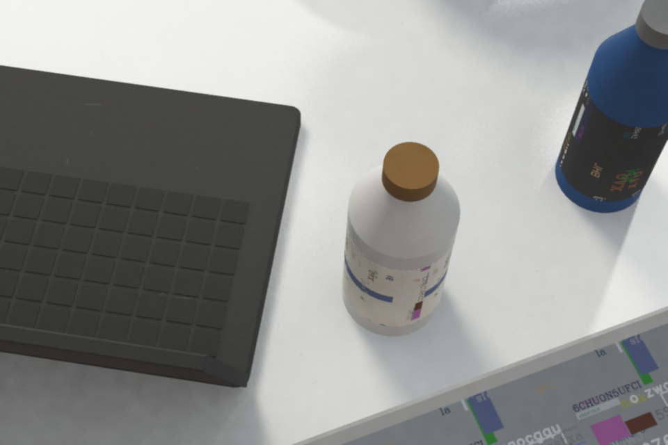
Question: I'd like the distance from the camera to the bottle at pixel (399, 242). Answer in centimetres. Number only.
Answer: 63.3

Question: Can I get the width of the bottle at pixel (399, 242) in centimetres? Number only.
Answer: 6.2

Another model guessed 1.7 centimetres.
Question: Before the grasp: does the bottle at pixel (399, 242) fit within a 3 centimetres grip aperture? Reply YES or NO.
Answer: NO

